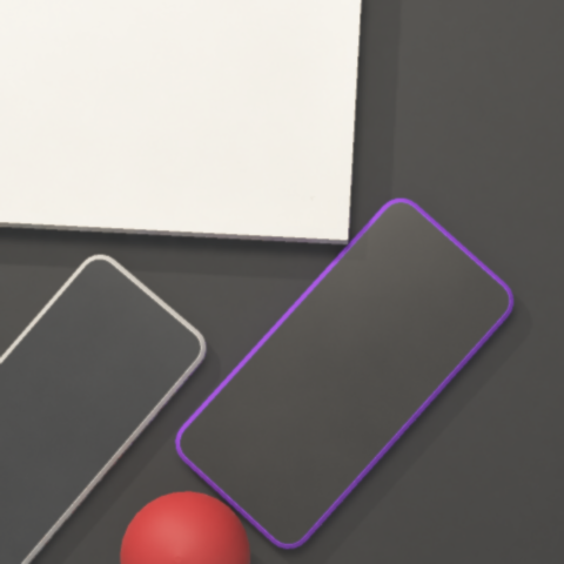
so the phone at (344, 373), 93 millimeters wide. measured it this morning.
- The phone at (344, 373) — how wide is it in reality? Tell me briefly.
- 93 millimeters
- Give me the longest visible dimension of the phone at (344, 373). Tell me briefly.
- 192 millimeters end to end.
